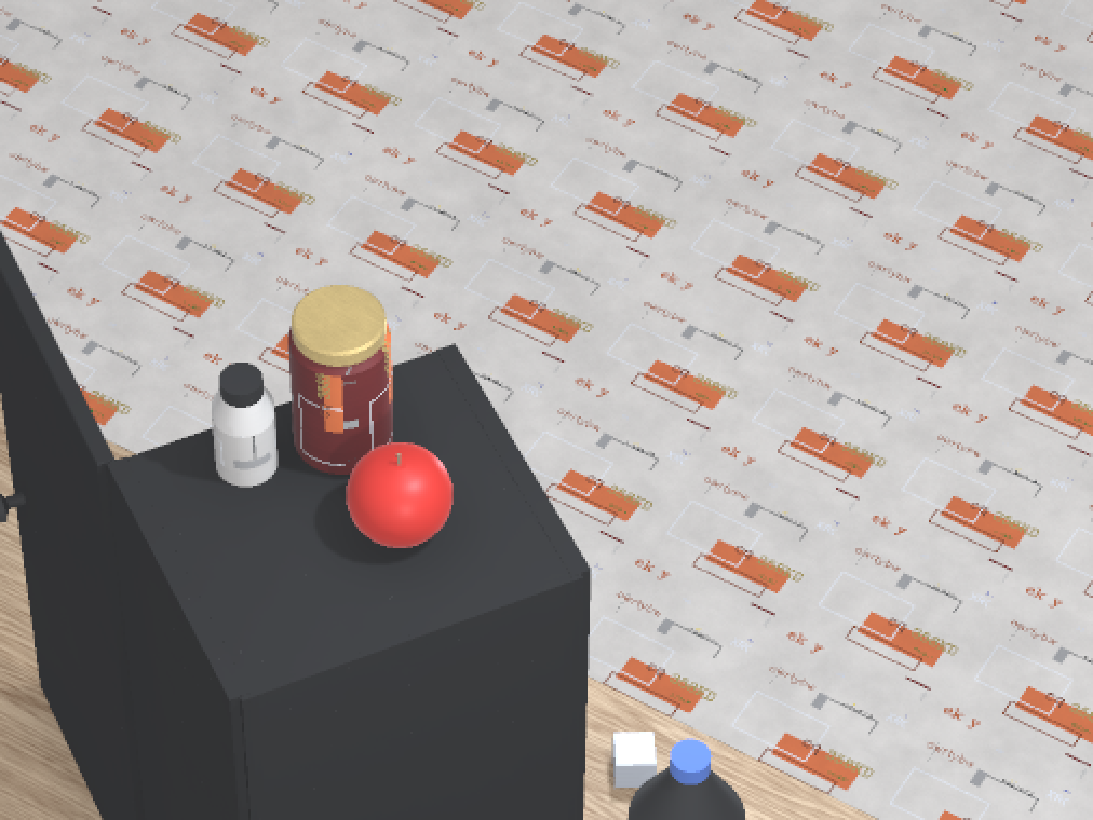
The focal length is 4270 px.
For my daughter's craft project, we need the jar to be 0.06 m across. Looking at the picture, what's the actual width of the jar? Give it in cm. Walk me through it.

Distance from the camera ≈ 290.7 cm
Edge pixels: (290, 381), (389, 377)
Size in pixels = √((389 - 290)² + (381 - 377)²) = 99 px
True size = distance from the camera × size in pixels / focal length = 290.7 × 99 / 4270 = 6.7 cm
